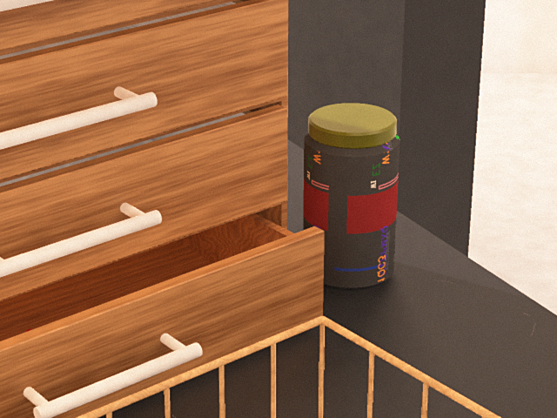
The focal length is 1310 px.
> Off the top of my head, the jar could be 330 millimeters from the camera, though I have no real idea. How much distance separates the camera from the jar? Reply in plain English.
The depth is 1132 millimeters.
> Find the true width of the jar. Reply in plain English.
Close to 81 millimeters.
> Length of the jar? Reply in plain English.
It measures roughly 167 millimeters.
